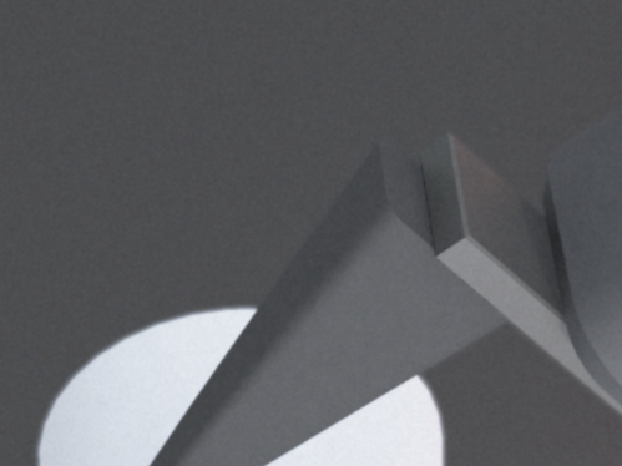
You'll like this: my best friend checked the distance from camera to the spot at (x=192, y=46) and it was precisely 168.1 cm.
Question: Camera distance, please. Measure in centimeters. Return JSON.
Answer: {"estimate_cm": 168.1}

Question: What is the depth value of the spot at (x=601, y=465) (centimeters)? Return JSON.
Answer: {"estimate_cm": 162.1}

